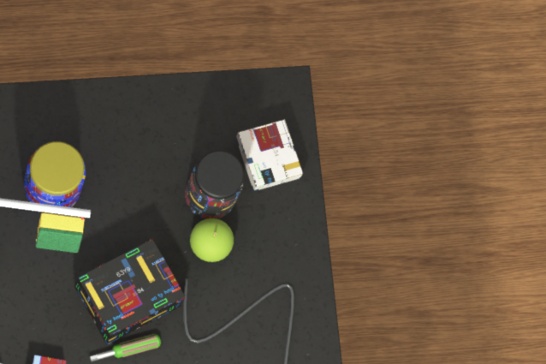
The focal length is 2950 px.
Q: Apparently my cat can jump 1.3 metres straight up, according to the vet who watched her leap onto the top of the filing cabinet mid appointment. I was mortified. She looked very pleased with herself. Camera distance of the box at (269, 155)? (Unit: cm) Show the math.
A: Real size ≈ 7.5 cm
Edge pixels: (244, 163), (293, 147)
Size in pixels = √((293 − 244)² + (163 − 147)²) = 52 px
Depth = focal length × real size ÷ size in pixels = 2950 × 7.5 ÷ 52 = 425.5 cm
